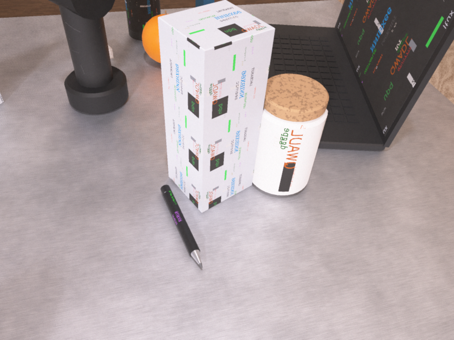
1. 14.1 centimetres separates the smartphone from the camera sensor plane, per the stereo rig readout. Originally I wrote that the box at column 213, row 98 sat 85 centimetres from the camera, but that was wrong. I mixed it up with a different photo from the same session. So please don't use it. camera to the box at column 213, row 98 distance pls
Approx. 34.7 centimetres.
